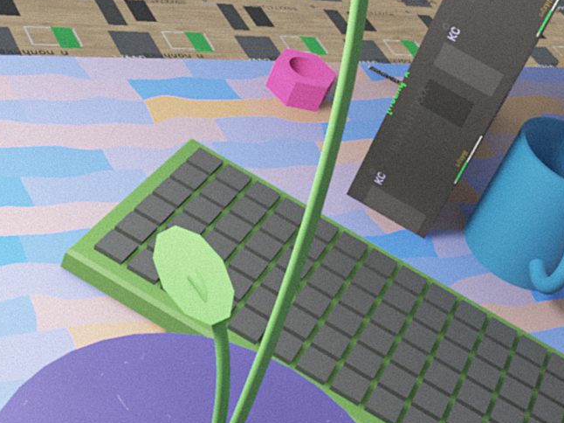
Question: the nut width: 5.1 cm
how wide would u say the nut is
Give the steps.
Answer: Real size = 5.1 cm (as stated)
So the width is 5.1 cm.
